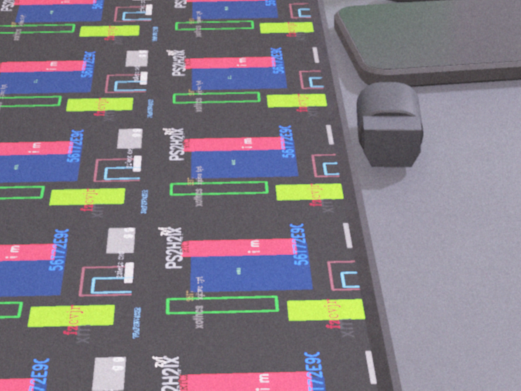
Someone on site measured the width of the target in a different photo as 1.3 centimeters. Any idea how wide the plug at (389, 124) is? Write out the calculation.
Distance ≈ 56.7 cm
Edge pixels: (357, 125), (422, 125)
Apparent size = 422 - 357 = 65 px
Focal length ≈ 1620 px
Real size = distance * apparent size / focal length = 56.7 * 65 / 1620 = 2.3 cm
